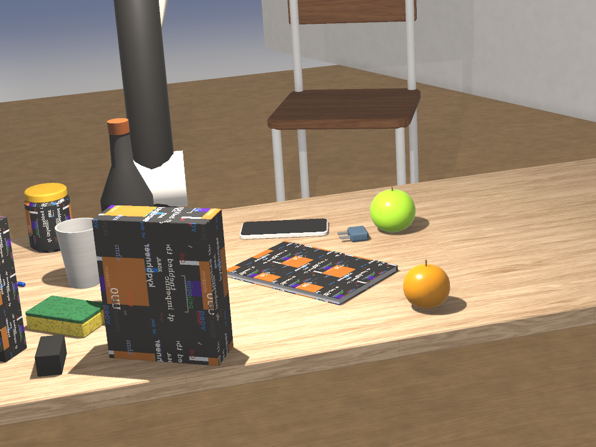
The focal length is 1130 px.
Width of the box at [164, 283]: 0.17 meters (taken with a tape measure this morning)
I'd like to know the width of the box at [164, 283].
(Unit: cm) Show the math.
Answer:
Actual size = 17.0 cm (given)
There's nothing to calculate: the width is 17.0 cm.
